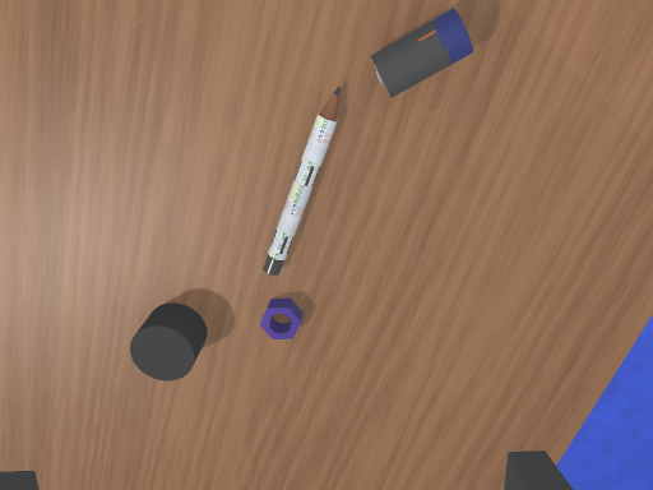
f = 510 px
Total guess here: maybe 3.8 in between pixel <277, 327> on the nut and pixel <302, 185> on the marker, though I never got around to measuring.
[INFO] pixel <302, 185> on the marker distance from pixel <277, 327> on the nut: 4.3 in
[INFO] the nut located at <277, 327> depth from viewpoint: 14.5 in
